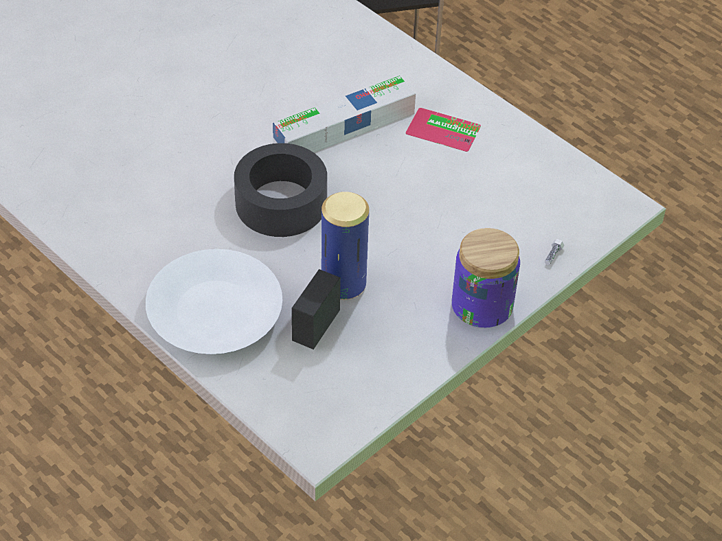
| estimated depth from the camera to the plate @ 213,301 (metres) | 1.8 |
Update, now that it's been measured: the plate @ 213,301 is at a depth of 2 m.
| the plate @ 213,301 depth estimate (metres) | 2 |
